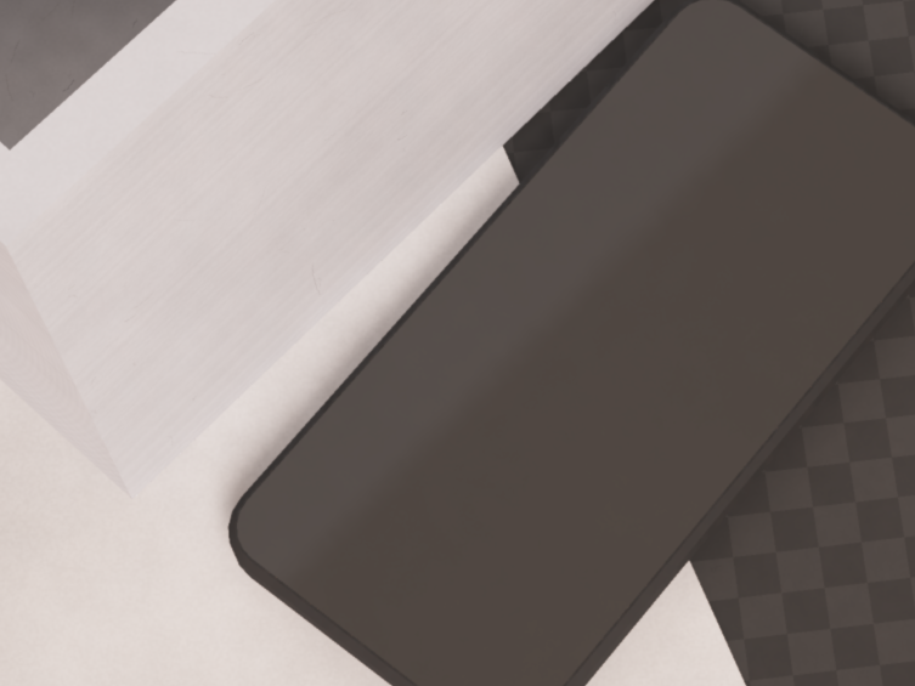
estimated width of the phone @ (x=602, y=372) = 0.077 m
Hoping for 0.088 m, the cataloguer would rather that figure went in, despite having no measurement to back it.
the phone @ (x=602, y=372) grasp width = 0.077 m
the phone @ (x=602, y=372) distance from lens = 0.63 m
